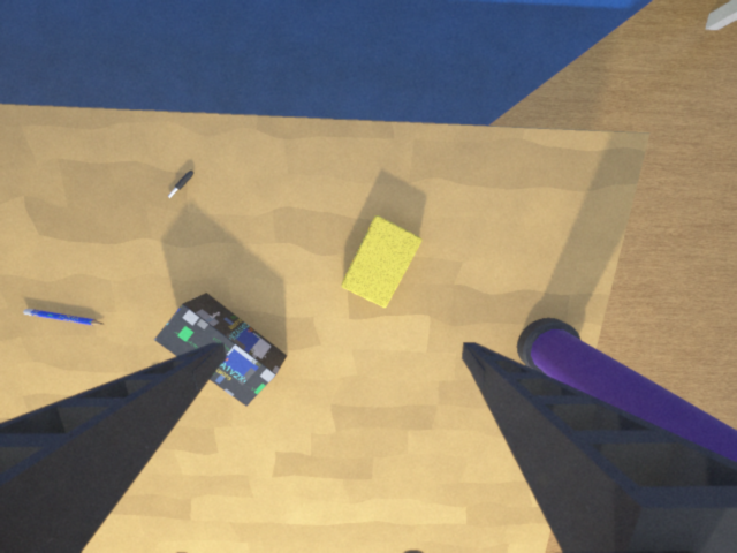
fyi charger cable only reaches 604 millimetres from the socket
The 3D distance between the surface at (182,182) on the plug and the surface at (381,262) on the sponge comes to 293 millimetres.
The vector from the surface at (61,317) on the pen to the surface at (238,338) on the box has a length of 284 millimetres.
